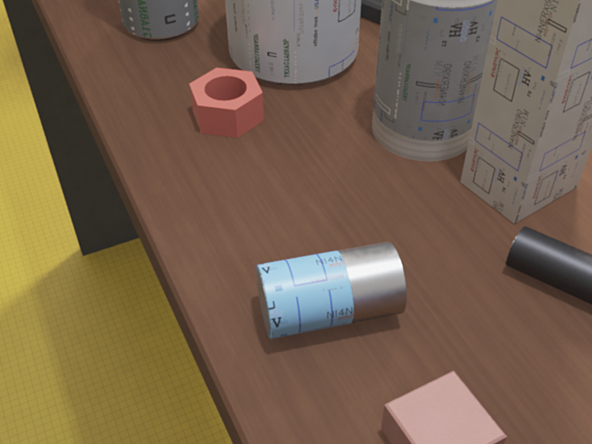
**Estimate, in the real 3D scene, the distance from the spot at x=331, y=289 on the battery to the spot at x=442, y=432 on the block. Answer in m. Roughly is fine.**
It comes to 0.07 m.

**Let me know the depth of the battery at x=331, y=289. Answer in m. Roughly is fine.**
0.32 m.

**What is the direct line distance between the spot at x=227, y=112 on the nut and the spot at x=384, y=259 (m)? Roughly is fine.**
About 0.15 m.

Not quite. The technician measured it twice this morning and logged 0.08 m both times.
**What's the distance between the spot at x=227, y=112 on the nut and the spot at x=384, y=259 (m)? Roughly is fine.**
0.08 m

